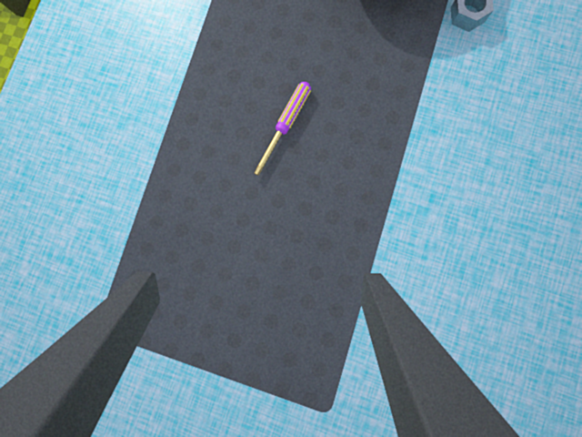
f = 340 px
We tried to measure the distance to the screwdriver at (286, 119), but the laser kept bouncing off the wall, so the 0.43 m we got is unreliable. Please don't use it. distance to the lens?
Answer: It's about 0.39 m away.
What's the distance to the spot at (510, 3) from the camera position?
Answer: Close to 0.4 m.
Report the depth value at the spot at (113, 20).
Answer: It's roughly 0.44 m from the lens.
